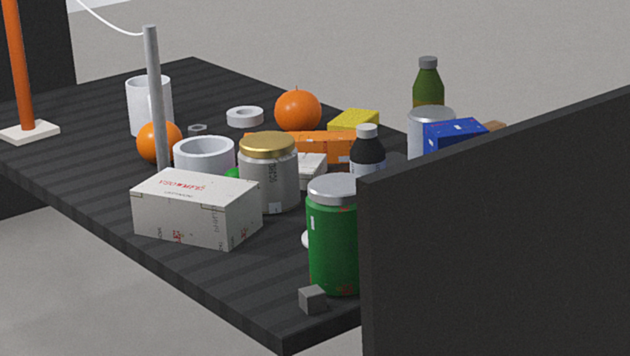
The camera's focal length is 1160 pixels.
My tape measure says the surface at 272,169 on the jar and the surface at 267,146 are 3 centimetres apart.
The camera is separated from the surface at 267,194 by 148 centimetres.
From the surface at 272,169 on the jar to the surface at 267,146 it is 3 centimetres.
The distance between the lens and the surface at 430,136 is 143 centimetres.
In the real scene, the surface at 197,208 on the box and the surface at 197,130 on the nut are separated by 39 centimetres, point to point.
